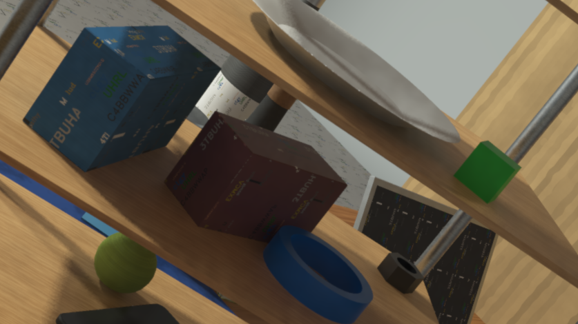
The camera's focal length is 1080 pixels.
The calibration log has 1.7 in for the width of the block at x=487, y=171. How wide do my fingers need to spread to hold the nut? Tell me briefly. The true width of the nut is 2 in.
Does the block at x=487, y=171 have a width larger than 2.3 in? no
